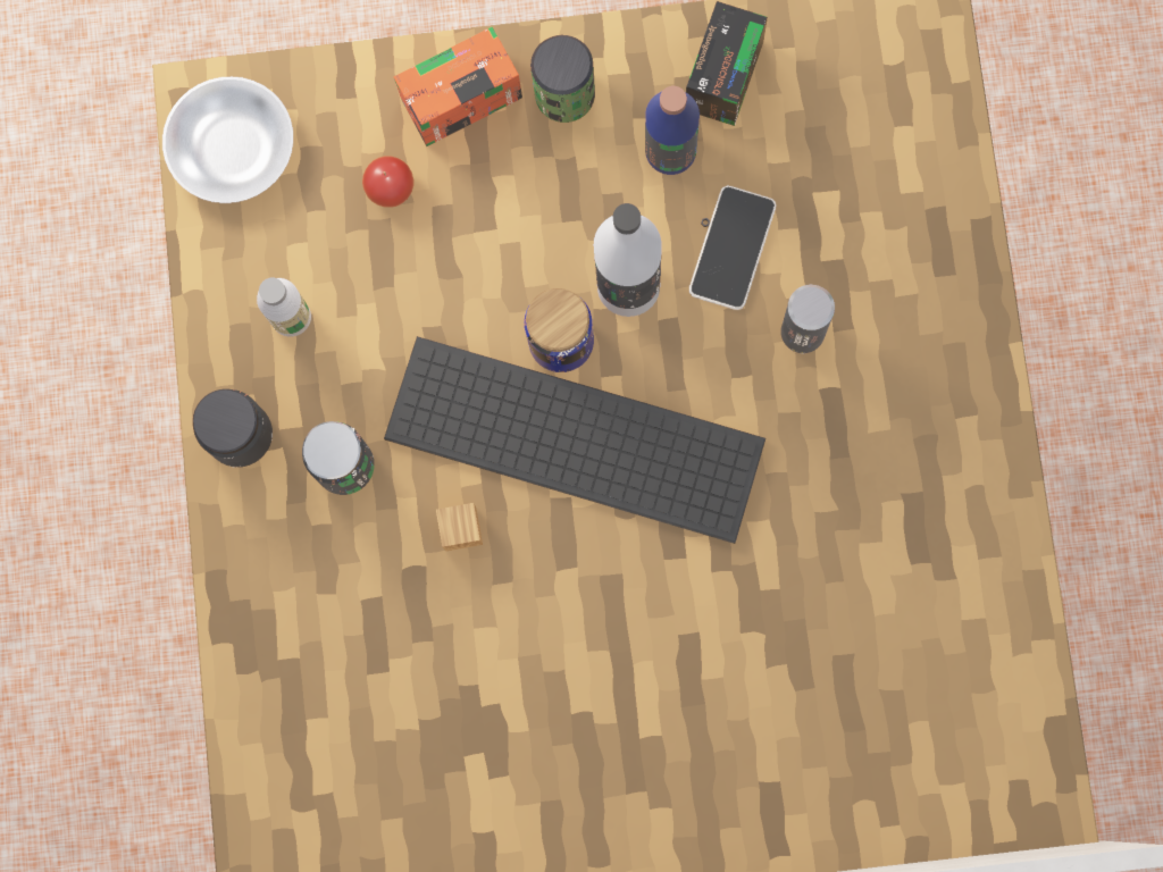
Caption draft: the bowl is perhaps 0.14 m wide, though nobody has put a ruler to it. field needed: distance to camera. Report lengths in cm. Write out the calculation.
Real size ≈ 15.7 cm
Endpoints: (162, 140), (292, 140)
Size in the image = 292 - 162 = 130 px
Focal length ≈ 2110 px
Depth = focal length · real size / size in the image = 2110 · 15.7 / 130 = 254.8 cm
